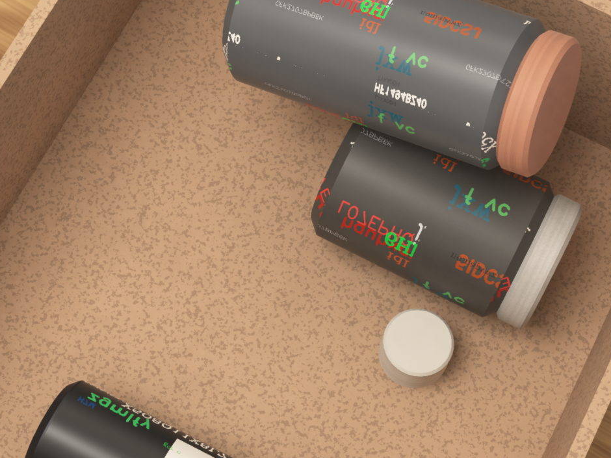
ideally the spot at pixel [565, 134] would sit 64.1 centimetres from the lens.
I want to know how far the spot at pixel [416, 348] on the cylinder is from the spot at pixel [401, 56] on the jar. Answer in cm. 14.9
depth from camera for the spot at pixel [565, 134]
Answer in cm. 89.7
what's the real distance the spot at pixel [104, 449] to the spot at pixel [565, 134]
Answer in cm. 29.7
